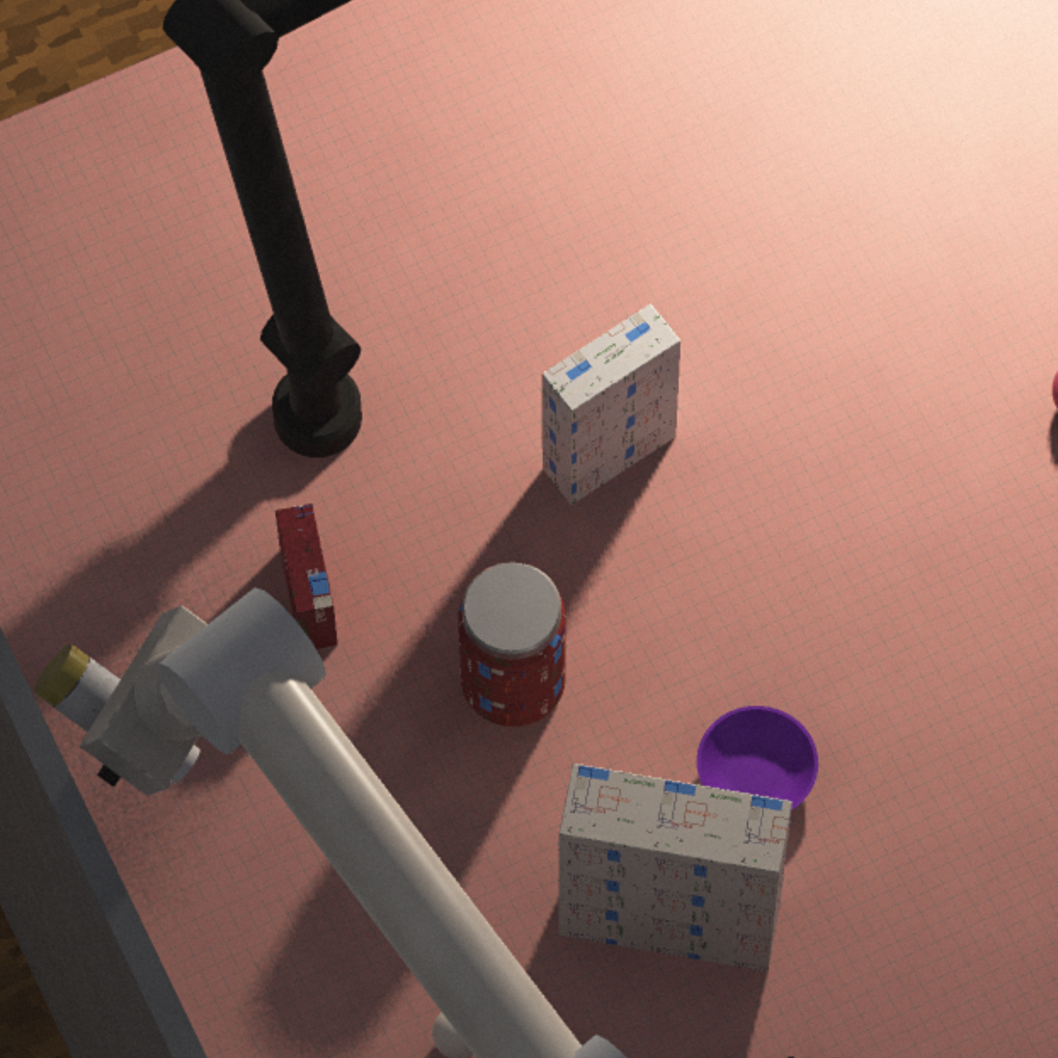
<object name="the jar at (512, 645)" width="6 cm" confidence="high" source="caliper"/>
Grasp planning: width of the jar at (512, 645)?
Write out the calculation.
Physical size ≈ 6.0 cm (from the question)
No estimate is needed, so the answer is 6.0 cm.
